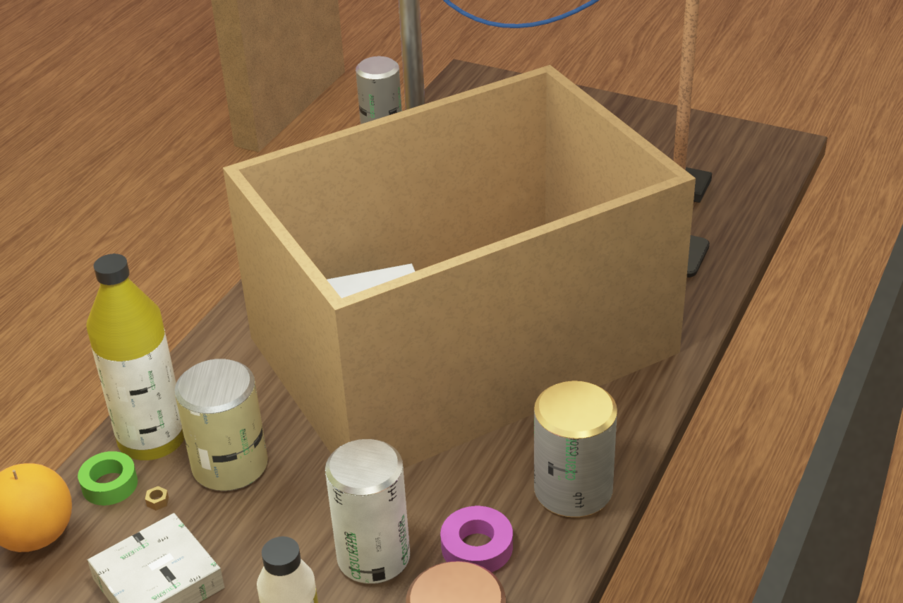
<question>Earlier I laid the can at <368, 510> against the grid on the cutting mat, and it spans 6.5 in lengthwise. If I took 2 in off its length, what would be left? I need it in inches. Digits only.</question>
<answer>4.5</answer>
